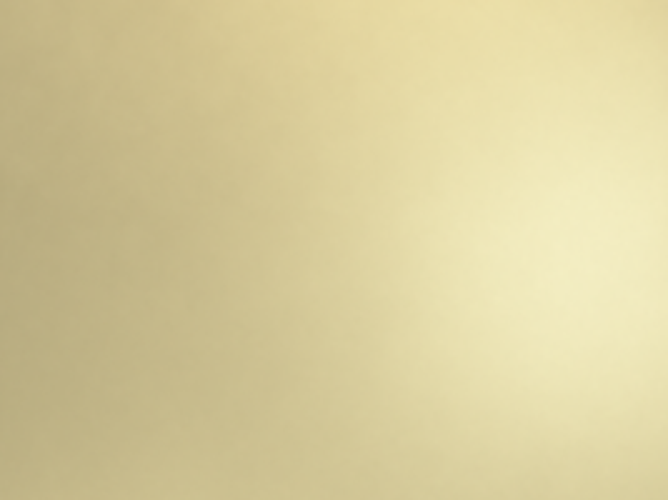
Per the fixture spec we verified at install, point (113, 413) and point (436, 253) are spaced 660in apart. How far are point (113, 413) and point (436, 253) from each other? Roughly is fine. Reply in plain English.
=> I think there's been a mix-up: it looks like 6in, not 660in.
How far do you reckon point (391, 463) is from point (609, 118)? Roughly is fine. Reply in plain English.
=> approx 8in
